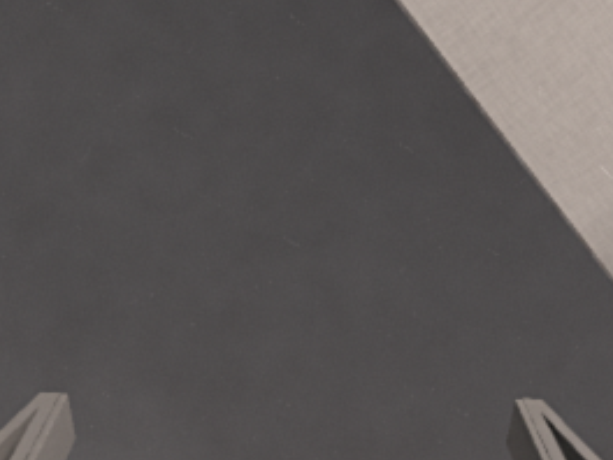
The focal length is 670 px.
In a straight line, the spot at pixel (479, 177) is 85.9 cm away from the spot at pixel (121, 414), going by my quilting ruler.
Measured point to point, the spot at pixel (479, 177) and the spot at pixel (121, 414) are 85.9 cm apart.
